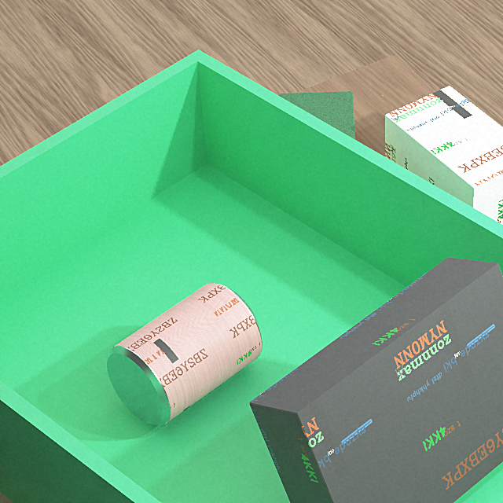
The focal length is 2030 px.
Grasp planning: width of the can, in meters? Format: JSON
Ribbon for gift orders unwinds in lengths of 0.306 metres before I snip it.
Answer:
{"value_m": 0.07}
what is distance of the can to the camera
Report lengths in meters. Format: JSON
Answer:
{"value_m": 1.61}
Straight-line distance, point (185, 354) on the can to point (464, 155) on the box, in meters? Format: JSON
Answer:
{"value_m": 0.34}
